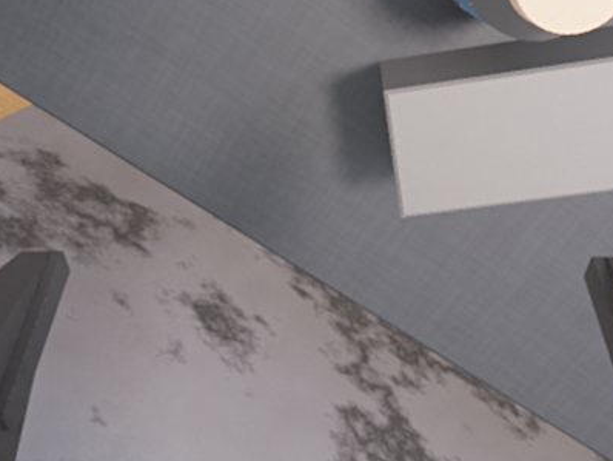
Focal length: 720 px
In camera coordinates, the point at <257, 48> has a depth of 12.3 in.
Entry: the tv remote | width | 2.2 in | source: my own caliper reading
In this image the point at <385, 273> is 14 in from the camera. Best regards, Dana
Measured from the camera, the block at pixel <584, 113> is 9.7 in away.
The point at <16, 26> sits 12.8 in from the camera.
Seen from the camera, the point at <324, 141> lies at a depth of 13.1 in.
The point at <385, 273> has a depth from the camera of 14 in.
